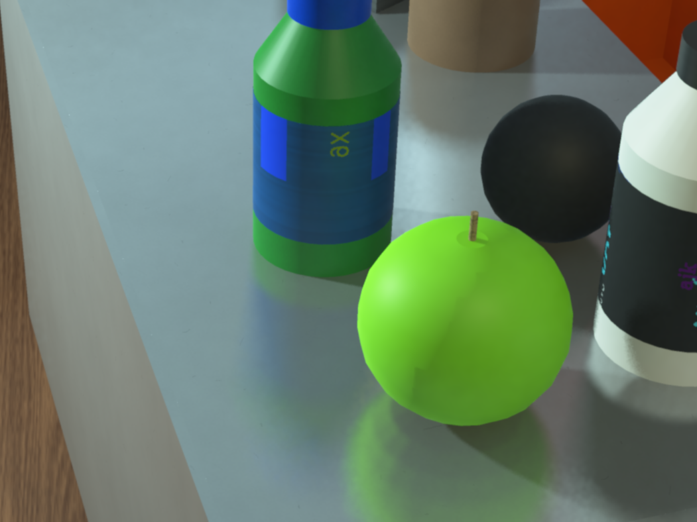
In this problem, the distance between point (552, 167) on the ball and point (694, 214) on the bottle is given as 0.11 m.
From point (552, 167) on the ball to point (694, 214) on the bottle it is 0.11 m.
